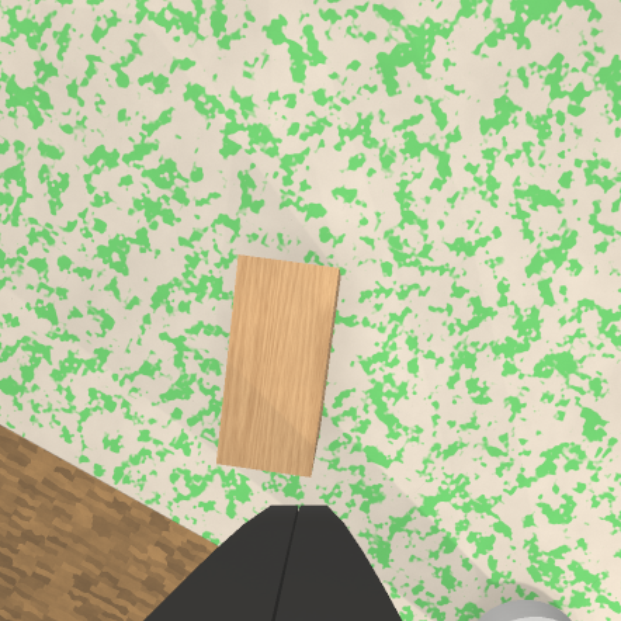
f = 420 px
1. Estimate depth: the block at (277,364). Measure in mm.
217 millimetres
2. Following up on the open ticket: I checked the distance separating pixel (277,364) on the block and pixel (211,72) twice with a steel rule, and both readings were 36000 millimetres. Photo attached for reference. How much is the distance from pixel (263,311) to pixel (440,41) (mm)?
220 millimetres
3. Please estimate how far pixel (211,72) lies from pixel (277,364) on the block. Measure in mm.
That 36000 millimetres doesn't fit this picture. I'd estimate 211 millimetres.
